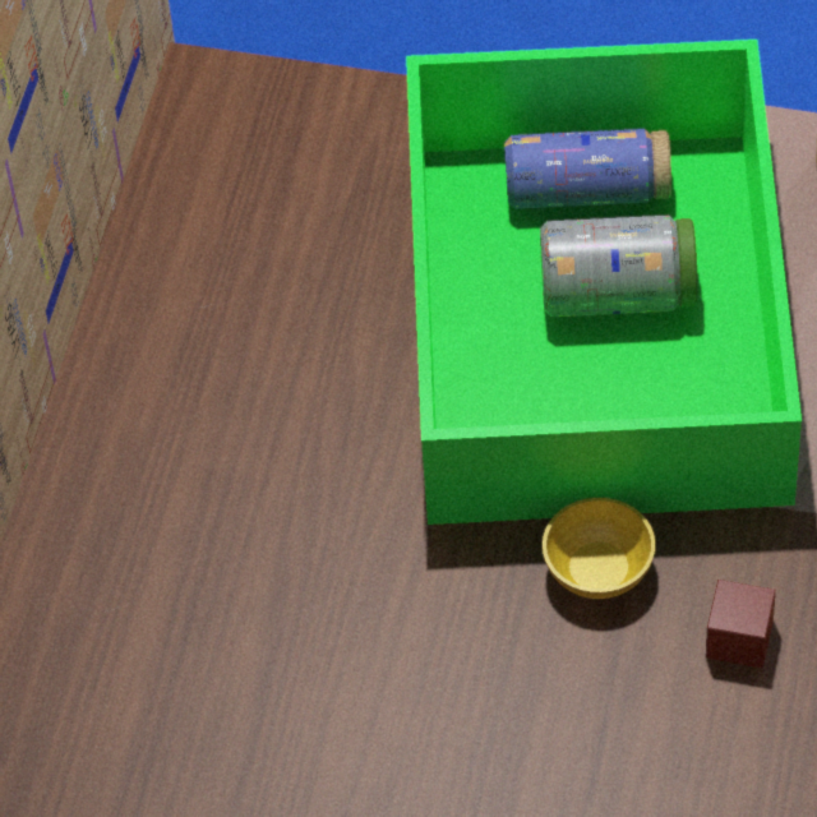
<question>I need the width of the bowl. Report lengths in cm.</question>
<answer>9 centimeters.</answer>
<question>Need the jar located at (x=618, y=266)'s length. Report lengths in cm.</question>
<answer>13 centimeters.</answer>
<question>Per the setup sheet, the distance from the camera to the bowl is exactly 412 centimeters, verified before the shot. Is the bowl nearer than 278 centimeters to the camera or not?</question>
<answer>No.</answer>
